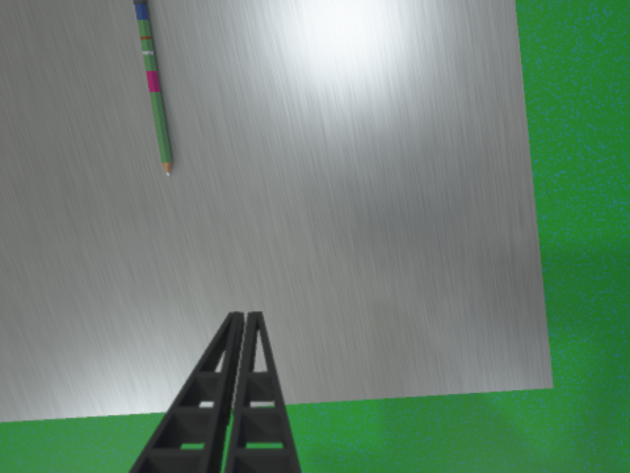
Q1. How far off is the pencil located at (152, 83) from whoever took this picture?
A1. 28.9 cm.

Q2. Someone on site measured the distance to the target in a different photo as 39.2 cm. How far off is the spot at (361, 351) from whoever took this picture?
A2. 31.7 cm.

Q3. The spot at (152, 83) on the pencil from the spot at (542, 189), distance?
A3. 23.6 cm.

